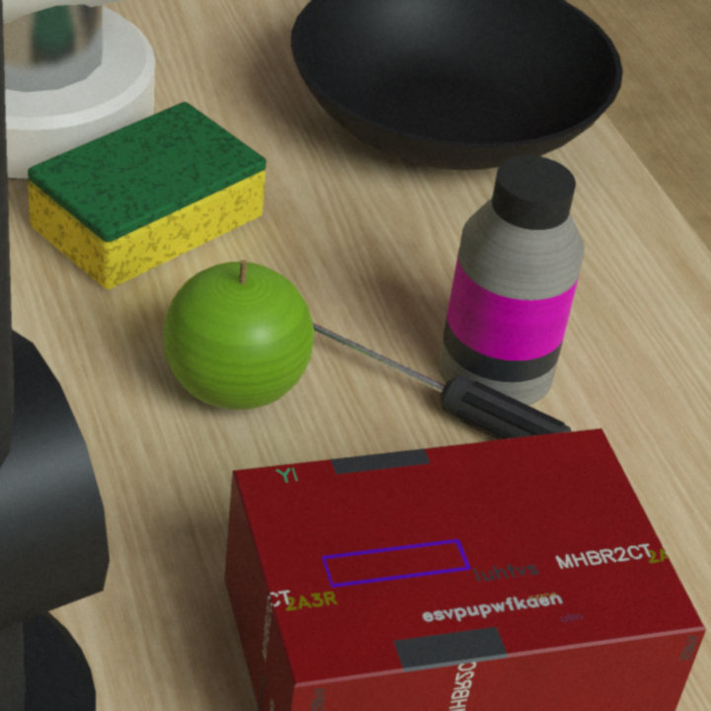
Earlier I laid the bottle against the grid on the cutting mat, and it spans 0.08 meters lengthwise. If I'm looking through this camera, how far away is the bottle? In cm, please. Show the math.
True size ≈ 8.0 cm (as stated)
Opposite edges: (489, 385), (543, 157)
Size in pixels = √((543 - 489)² + (385 - 157)²) = 234 px
Focal length ≈ 1690 px
Distance from the camera = focal length × true size / size in pixels = 1690 × 8.0 / 234 = 57.8 cm
